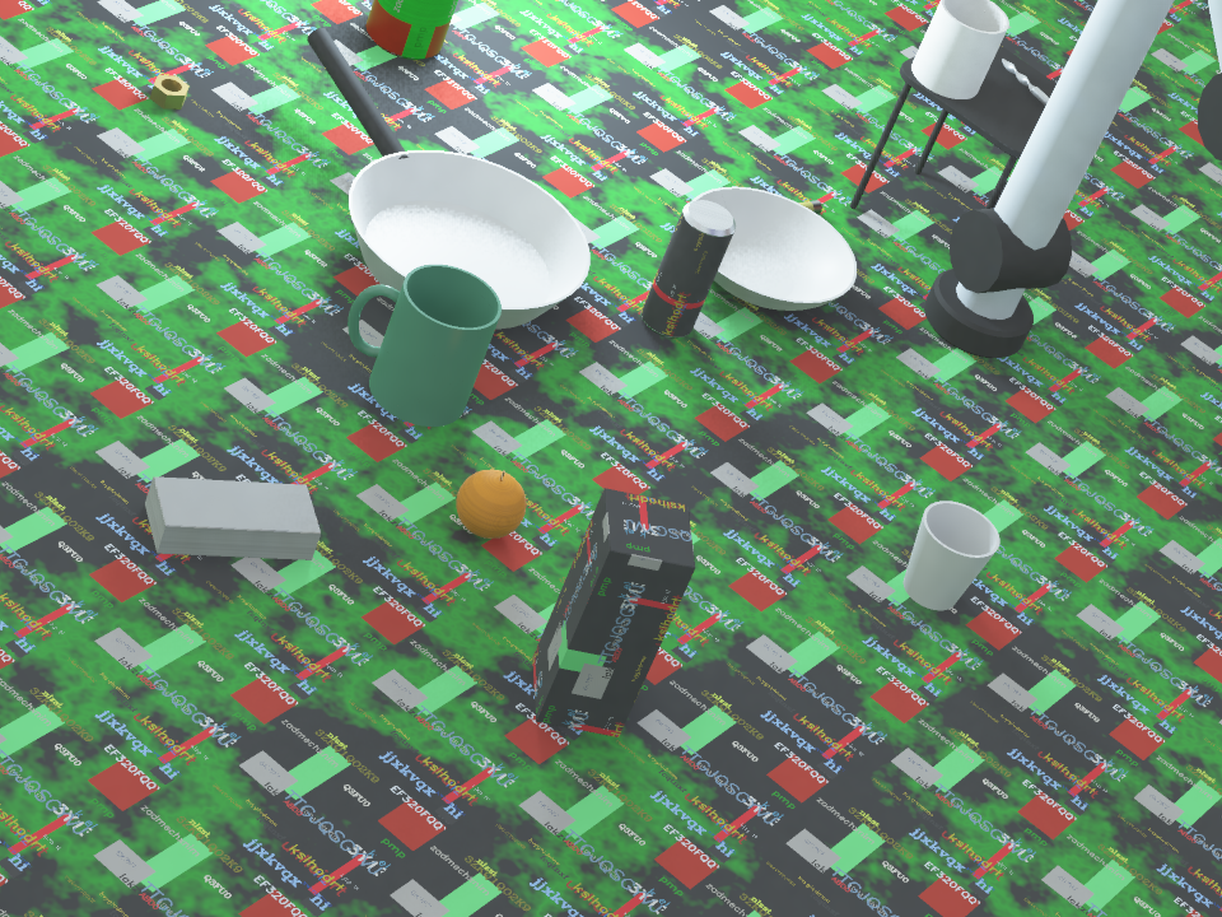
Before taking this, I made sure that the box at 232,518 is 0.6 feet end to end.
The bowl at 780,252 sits 14.1 feet from the camera.
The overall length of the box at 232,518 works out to 0.6 feet.
